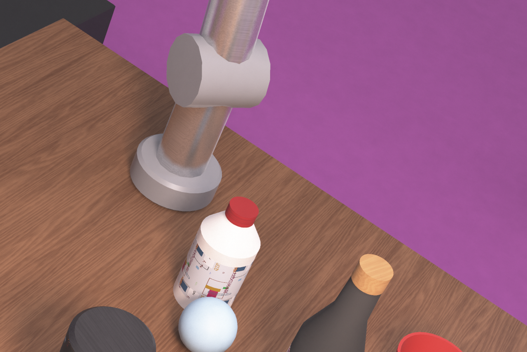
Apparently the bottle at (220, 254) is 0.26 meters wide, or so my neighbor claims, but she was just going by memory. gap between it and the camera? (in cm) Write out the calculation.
True span: about 6.1 cm
Edge pixels: (192, 243), (249, 269)
Span in the image = sqrt((249 - 192)^2 + (269 - 243)^2) = 63 px
Focal length: about 1140 px
Distance from the camera = focal length * true span / span in the image = 1140 * 6.1 / 63 = 110.4 cm
